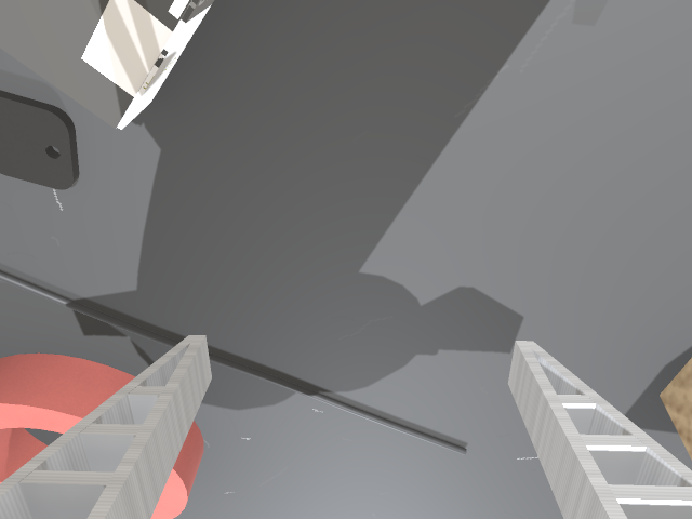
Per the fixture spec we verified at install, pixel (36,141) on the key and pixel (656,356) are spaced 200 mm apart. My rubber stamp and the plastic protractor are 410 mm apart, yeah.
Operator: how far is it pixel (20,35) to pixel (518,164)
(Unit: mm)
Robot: 113 mm
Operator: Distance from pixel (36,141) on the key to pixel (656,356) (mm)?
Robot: 200 mm
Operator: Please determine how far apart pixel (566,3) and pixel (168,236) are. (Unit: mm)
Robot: 119 mm
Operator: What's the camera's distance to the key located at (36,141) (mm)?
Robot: 125 mm
